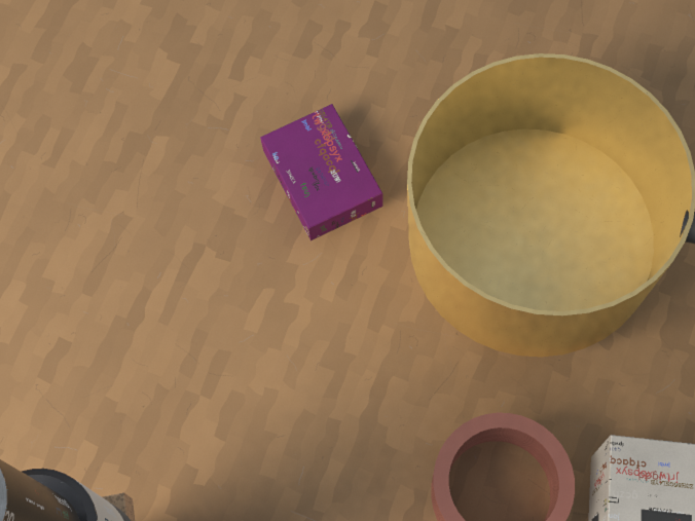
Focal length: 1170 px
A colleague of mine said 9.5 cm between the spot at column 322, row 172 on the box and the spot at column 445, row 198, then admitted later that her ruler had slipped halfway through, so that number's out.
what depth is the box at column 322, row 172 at 91.8 cm
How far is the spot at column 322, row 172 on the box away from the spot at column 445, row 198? 10.2 cm
